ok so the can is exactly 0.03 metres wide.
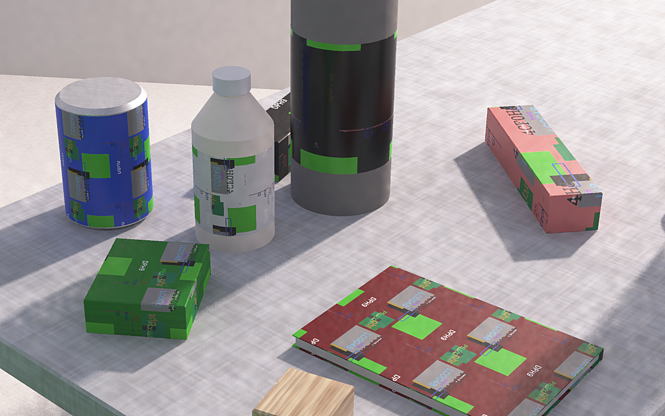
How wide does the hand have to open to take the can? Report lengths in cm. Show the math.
Physical size ≈ 3.0 cm (as stated)
There's nothing to calculate: the width is 3.0 cm.
